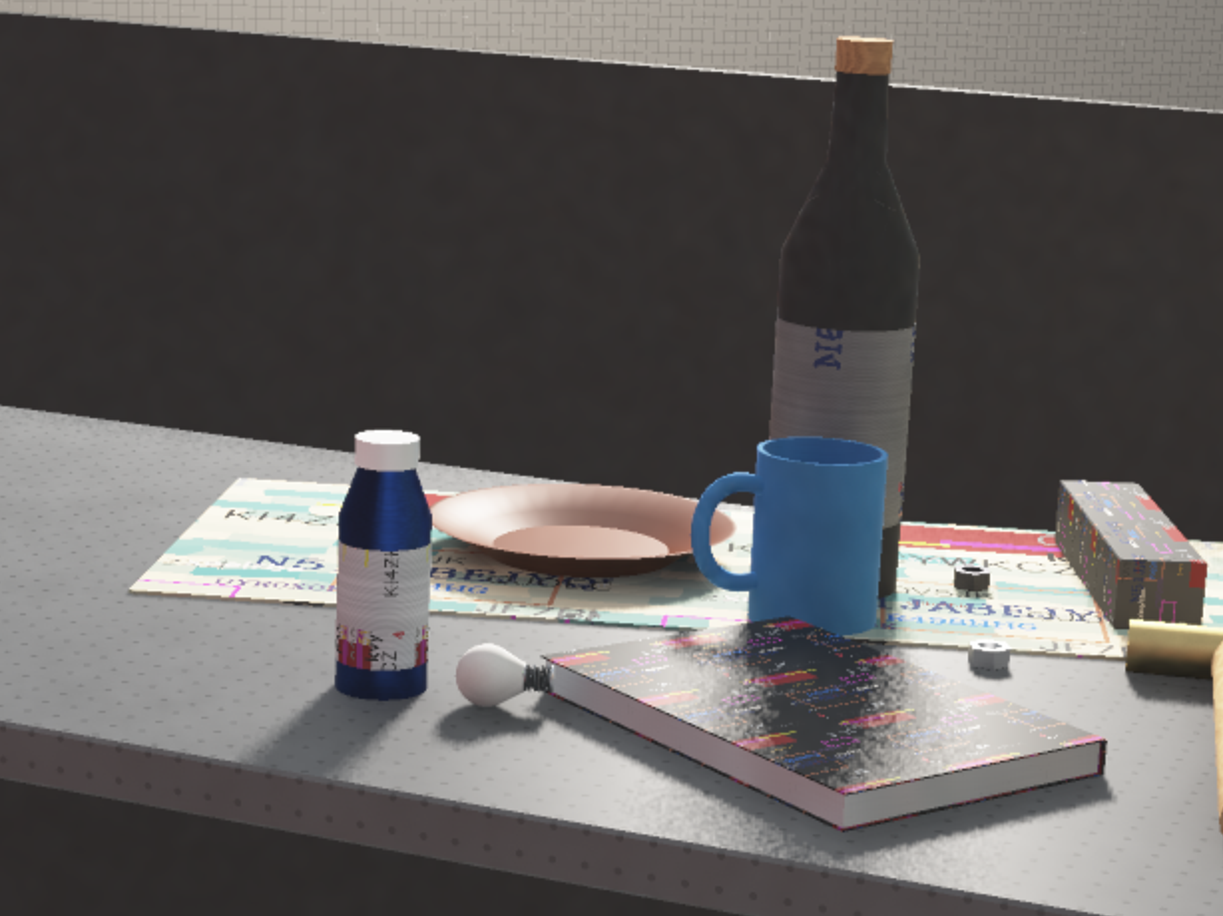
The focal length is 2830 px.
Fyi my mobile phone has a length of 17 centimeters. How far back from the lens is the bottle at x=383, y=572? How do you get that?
True size ≈ 12.8 cm
Endpoints: (381, 700), (386, 431)
Apparent size = √((386 − 381)² + (700 − 431)²) = 269 px
Distance = focal length × true size ÷ apparent size = 2830 × 12.8 ÷ 269 = 134.7 cm
